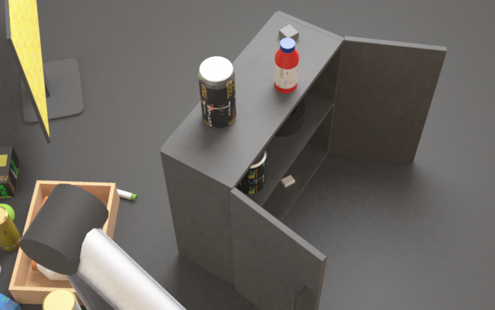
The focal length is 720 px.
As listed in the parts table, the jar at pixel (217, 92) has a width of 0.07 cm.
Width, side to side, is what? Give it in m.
That 0.07 cm doesn't fit this picture. I'd estimate 0.07 meters.
